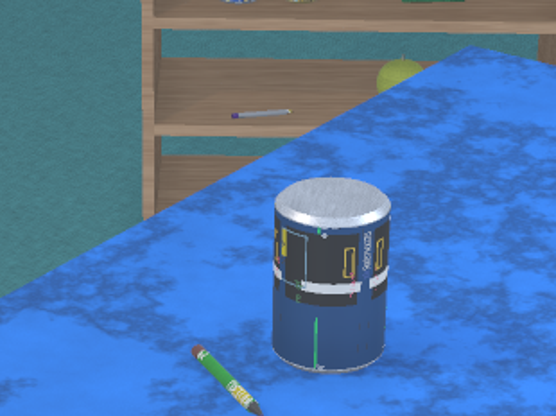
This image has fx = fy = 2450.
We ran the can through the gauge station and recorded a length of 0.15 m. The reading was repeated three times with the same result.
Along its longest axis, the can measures 0.15 m.
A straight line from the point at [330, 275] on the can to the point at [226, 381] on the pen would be 0.11 m long.
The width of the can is 0.09 m.
